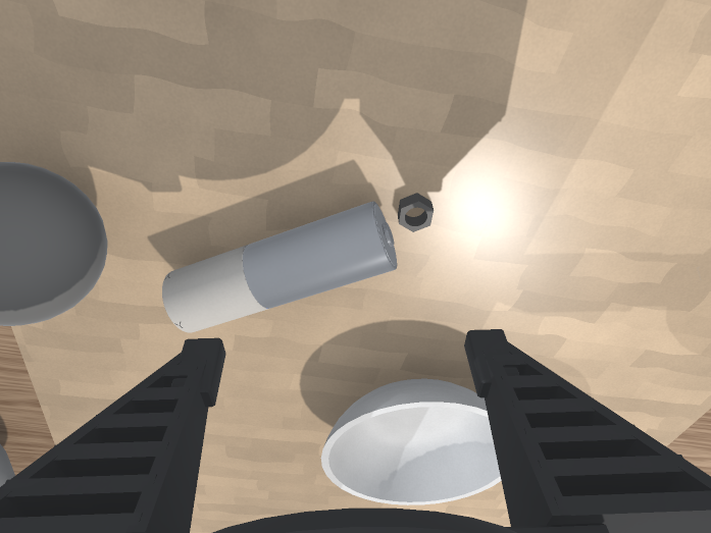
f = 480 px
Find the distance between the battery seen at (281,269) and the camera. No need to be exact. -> About 5 inches from the camera.
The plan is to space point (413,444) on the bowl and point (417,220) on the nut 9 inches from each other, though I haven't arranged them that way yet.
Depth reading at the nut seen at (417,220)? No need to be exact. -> I'd say 6 inches.
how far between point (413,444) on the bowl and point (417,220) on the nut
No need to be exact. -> Close to 5 inches.
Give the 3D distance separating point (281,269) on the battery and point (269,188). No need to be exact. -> Just about 1 inch.
